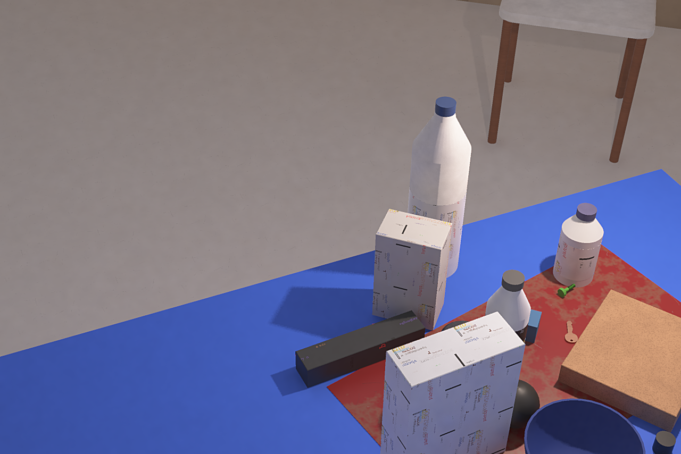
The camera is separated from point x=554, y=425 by 4.4 ft.
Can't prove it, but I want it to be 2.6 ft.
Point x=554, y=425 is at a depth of 4.4 ft.
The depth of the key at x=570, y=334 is 4.9 ft.
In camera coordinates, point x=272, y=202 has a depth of 9.5 ft.
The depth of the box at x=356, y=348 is 4.7 ft.
